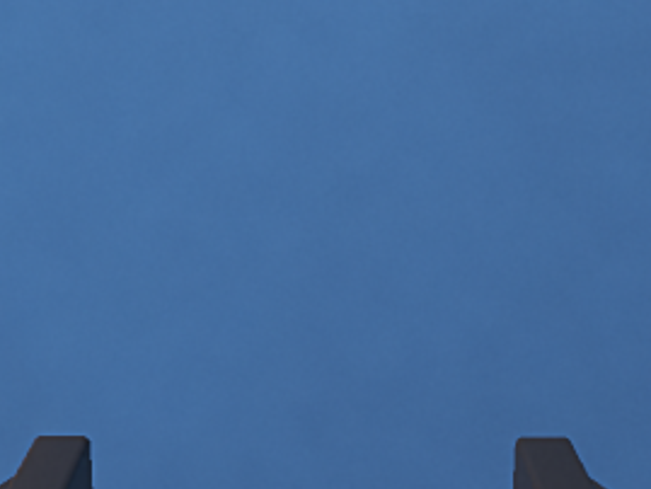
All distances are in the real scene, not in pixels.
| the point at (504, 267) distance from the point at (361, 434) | 6 cm |
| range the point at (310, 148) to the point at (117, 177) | 5 cm |
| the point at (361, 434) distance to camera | 27 cm |
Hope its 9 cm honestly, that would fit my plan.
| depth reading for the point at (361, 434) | 27 cm |
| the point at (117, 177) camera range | 28 cm |
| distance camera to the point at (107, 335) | 29 cm |
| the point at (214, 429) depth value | 29 cm |
